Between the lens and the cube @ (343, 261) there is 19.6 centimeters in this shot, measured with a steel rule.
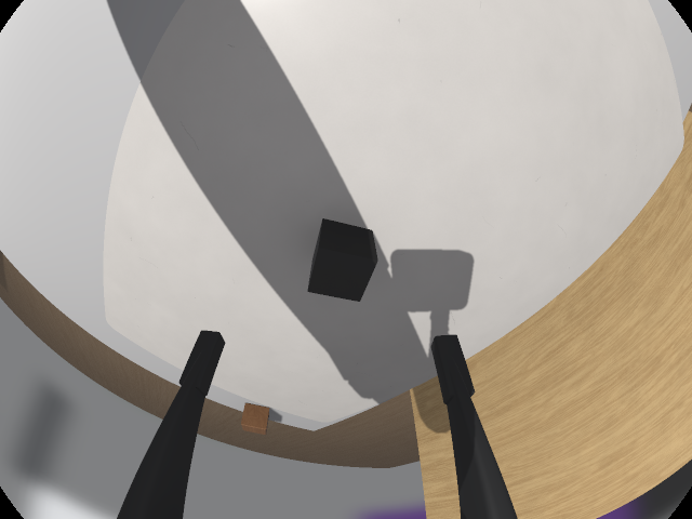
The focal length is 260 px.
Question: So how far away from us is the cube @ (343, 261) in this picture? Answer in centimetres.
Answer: 19.6

